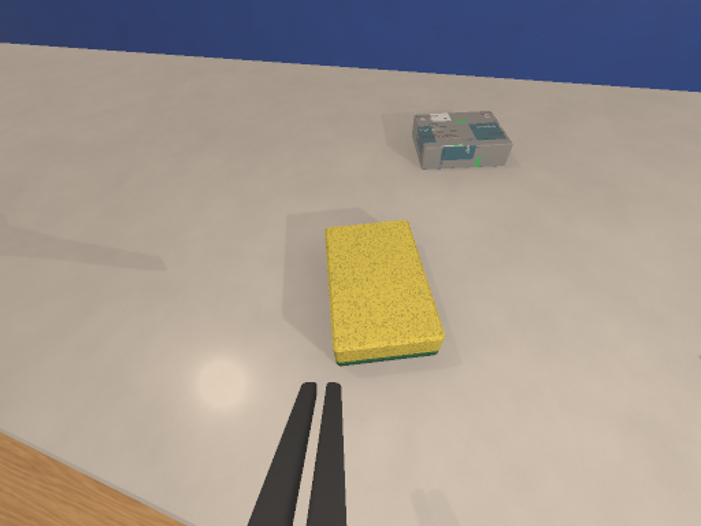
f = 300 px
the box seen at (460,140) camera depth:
311 mm.
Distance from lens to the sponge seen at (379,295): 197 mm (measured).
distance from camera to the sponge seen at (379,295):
197 mm.
